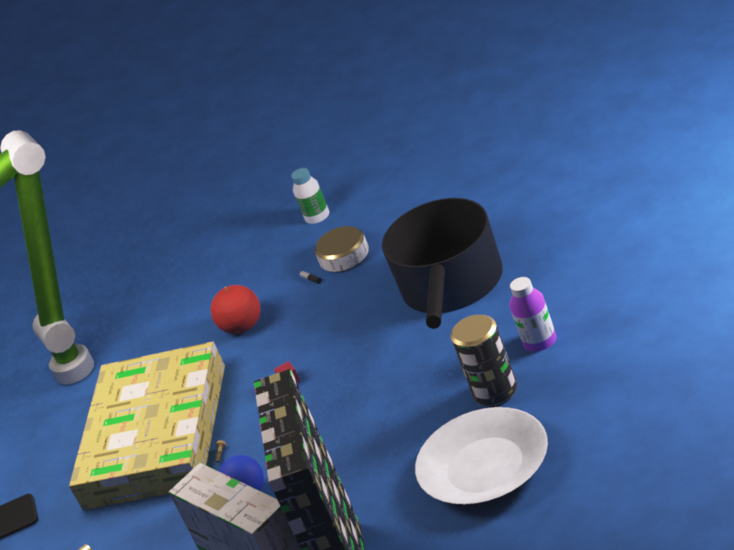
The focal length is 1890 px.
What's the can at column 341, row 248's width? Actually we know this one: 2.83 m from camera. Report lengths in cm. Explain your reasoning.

Distance from the camera = 283.0 cm (from the question)
Endpoints: (317, 258), (365, 239)
Size in the image = sqrt((365 - 317)^2 + (258 - 239)^2) = 52 px
True size = distance from the camera * size in the image / focal length = 283.0 * 52 / 1890 = 7.8 cm
